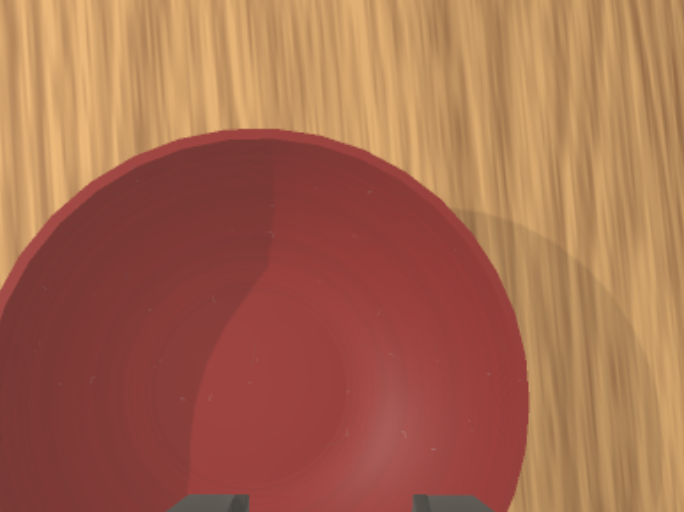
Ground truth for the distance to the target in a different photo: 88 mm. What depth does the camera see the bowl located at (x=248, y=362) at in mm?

267

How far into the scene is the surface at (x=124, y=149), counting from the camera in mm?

269

